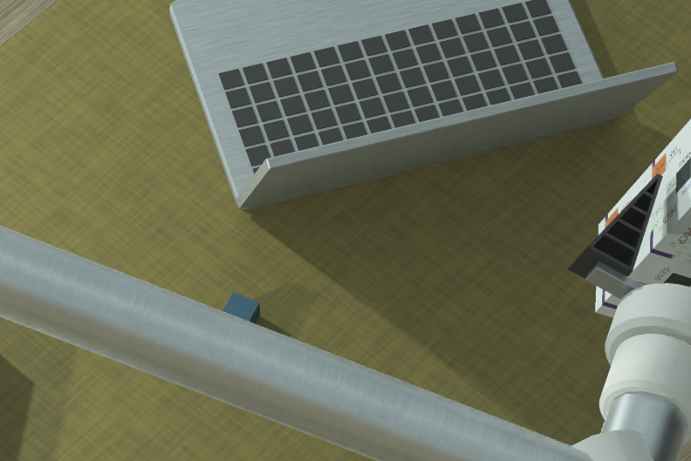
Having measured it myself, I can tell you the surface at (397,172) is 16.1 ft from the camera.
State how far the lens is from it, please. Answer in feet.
16.1 ft
